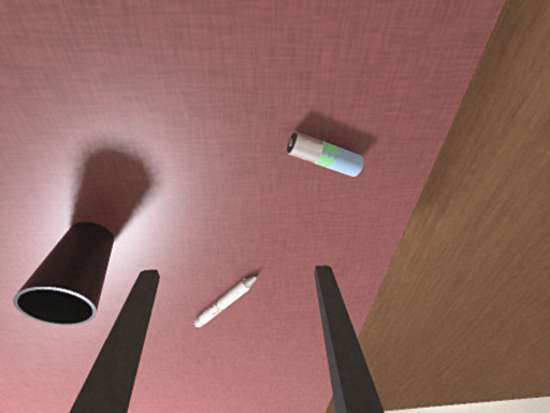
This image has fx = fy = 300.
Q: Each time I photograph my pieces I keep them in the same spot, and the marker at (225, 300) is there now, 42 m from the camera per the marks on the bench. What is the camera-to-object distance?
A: About 42.5 cm, going by the photo. Is 42 m a typo?
